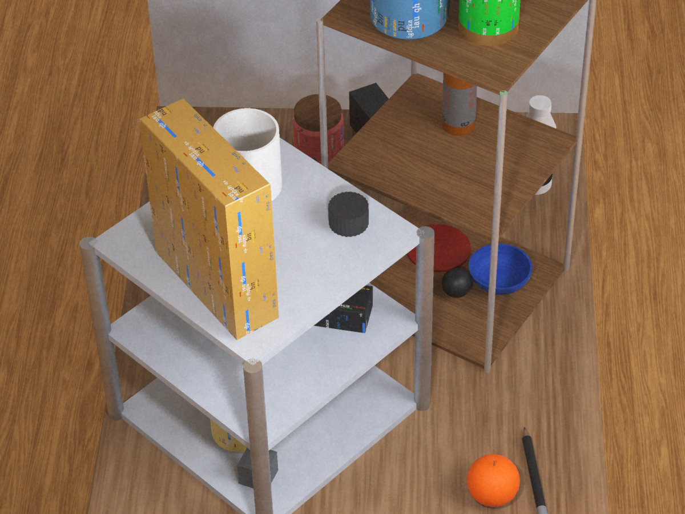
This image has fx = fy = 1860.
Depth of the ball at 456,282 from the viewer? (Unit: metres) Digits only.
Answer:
2.45
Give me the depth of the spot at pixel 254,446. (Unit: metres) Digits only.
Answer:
2.08
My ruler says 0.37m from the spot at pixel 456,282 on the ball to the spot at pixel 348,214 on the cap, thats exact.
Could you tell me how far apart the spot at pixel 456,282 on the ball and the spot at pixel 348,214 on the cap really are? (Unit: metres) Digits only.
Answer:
0.37
